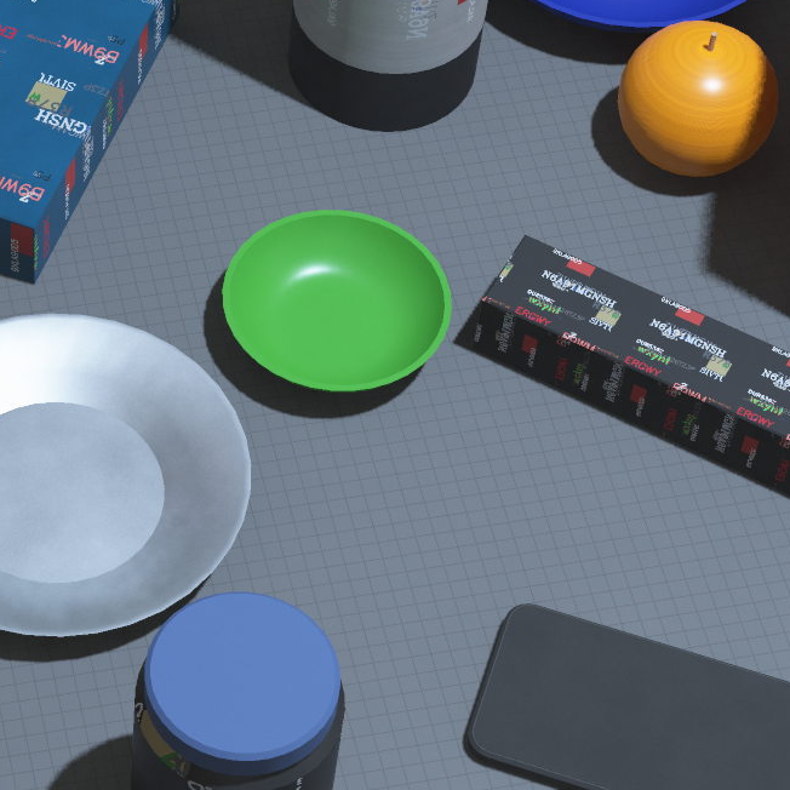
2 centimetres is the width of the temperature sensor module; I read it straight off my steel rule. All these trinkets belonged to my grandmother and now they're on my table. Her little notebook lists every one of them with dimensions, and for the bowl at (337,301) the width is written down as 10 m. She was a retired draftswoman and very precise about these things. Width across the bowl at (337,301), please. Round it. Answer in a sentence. It looks closer to 10 centimetres, so I'd double-check that 10 m.
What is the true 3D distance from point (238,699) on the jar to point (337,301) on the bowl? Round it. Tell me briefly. 29 centimetres
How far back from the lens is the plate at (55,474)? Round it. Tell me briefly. Approximately 130 centimetres.
